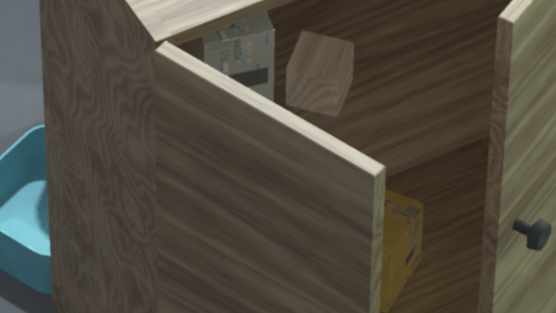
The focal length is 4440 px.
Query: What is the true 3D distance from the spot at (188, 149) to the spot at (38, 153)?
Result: Approximately 1.9 feet
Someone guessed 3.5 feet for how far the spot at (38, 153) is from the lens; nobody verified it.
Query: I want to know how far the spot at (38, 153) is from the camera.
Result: Approximately 13.2 feet
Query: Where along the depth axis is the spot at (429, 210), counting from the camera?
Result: Approximately 13.1 feet
